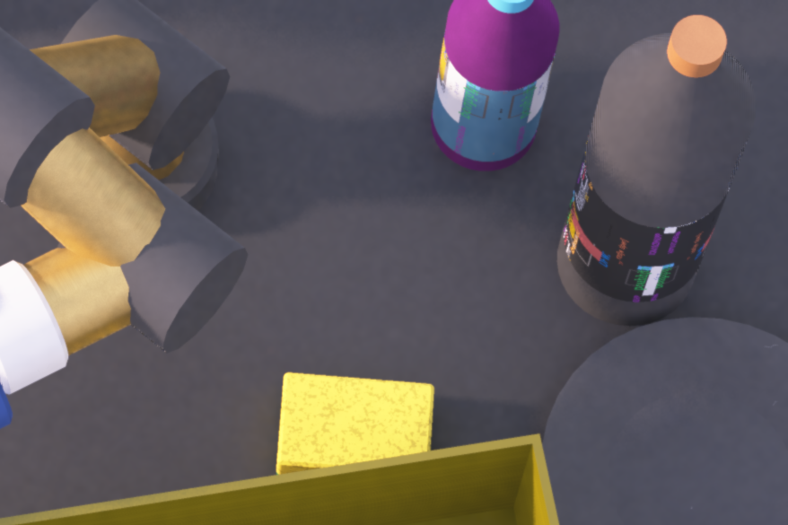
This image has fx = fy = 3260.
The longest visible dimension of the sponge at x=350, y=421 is 0.09 metres.
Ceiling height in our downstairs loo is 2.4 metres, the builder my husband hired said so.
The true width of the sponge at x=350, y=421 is 0.05 metres.
